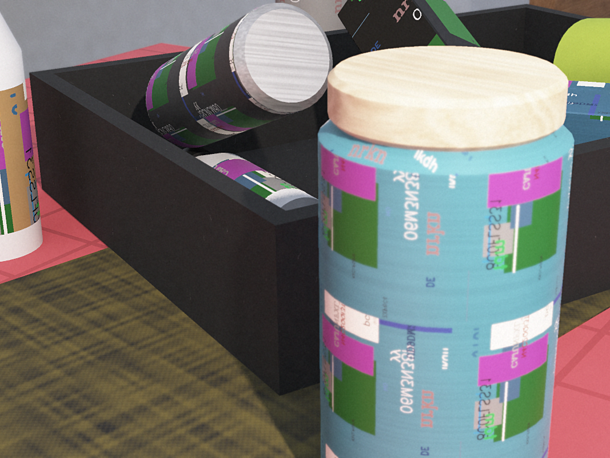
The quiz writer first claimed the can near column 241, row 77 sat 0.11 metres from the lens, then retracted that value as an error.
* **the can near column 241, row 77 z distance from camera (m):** 0.5
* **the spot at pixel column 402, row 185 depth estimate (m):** 0.297
